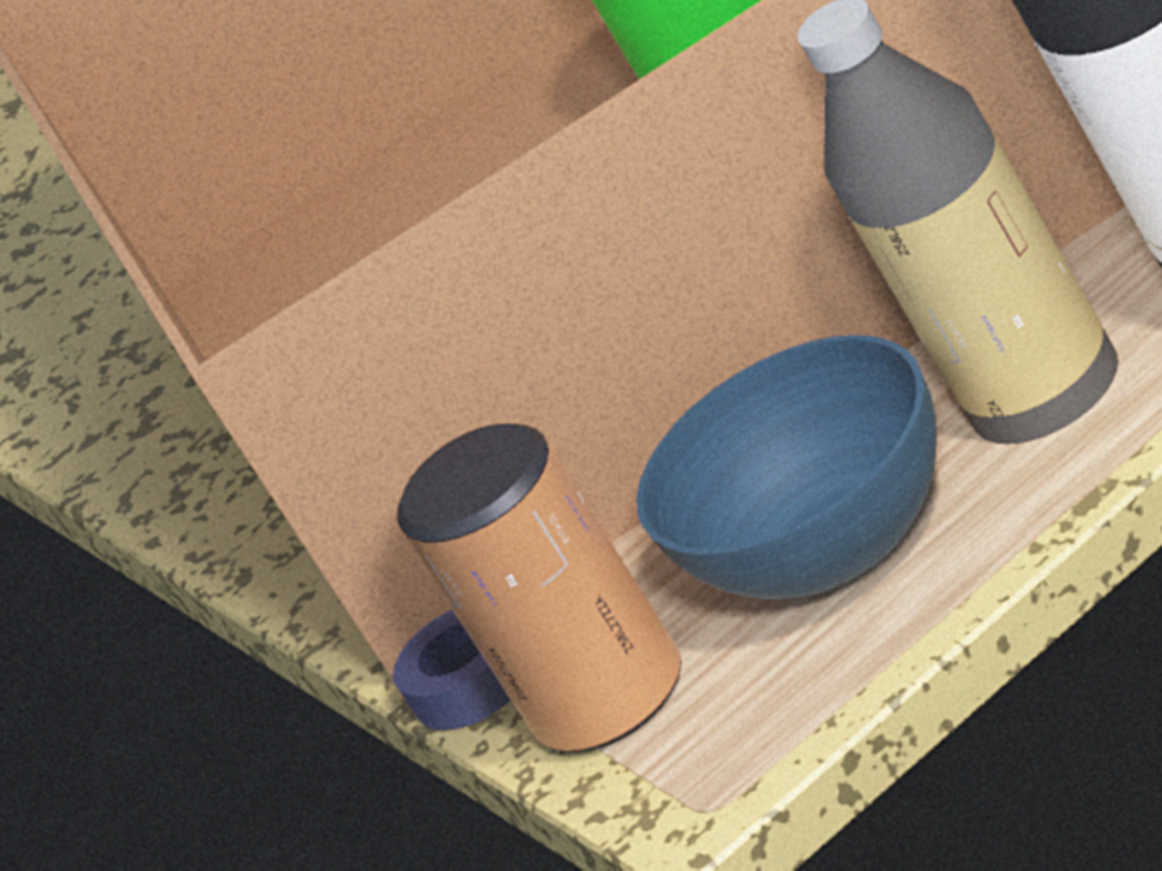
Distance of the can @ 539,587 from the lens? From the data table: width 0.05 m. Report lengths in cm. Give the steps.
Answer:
Real span ≈ 5.0 cm (given)
Edge pixels: (468, 634), (609, 542)
Apparent span = √((609 − 468)² + (634 − 542)²) = 168 px
Focal length ≈ 6820 px
Depth = focal length × real span ÷ apparent span = 6820 × 5.0 ÷ 168 = 203.0 cm
